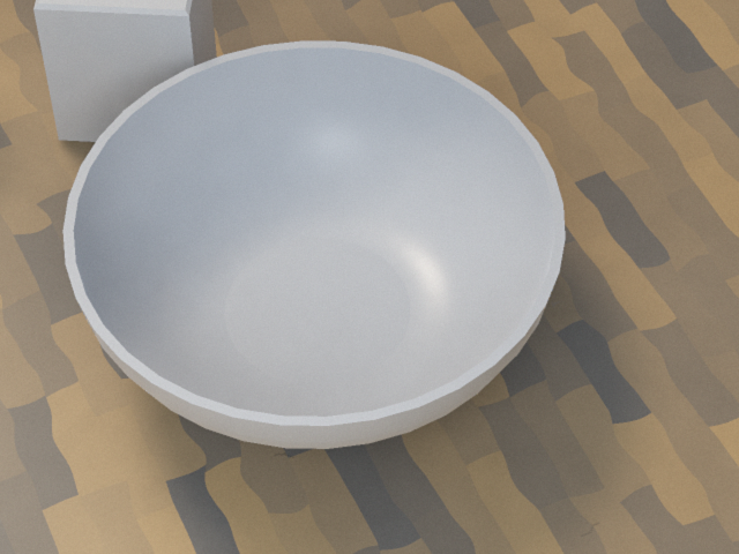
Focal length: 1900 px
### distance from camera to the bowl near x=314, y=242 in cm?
Roughly 60 centimetres.

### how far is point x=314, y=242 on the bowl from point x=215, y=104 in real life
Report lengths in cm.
Roughly 5 centimetres.

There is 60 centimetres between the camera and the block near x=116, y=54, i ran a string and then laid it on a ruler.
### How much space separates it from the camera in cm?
60 centimetres.

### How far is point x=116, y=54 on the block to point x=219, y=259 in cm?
Roughly 7 centimetres.

